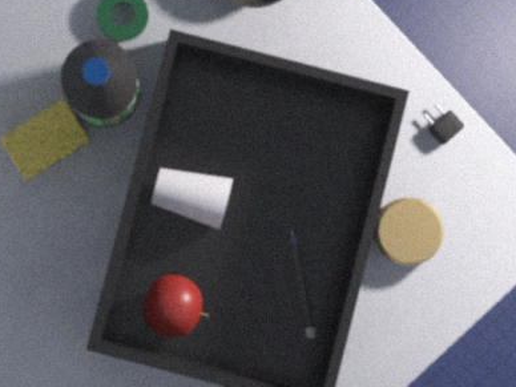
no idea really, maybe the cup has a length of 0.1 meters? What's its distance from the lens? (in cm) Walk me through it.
Physical span ≈ 8.9 cm
Opposite edges: (155, 186), (225, 203)
Apparent span = √((225 - 155)² + (203 - 186)²) = 72 px
Focal length ≈ 1920 px
Distance = focal length · physical span / apparent span = 1920 · 8.9 / 72 = 237.3 cm
